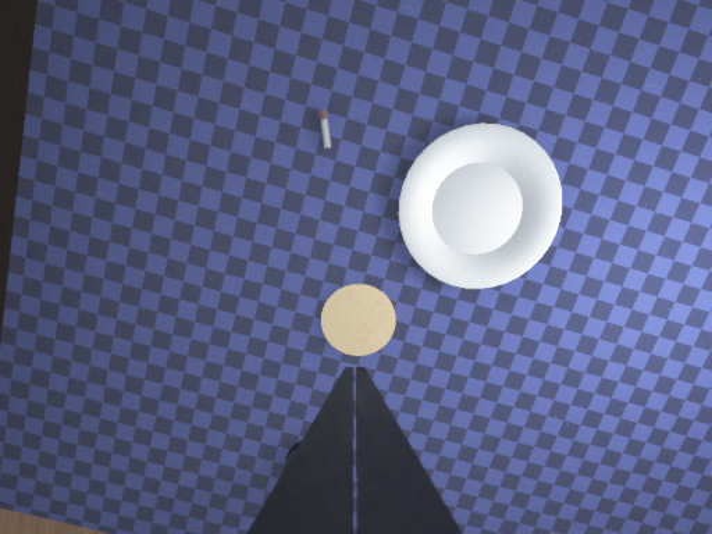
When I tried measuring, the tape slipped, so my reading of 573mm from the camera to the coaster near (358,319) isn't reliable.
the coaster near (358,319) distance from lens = 471mm.
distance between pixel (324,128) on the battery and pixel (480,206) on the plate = 224mm.
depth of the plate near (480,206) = 444mm.
